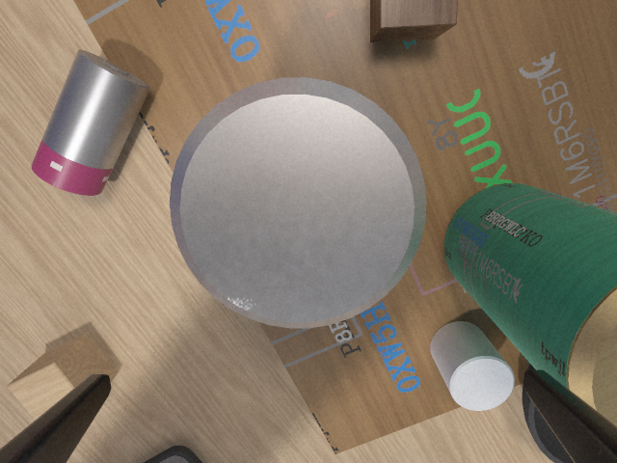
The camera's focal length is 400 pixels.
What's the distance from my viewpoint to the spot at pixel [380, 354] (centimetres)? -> About 24.7 centimeters.
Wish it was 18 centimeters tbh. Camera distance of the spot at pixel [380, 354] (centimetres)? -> That's 24.7 centimeters.
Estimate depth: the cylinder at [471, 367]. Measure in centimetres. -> It's 20.5 centimeters away.
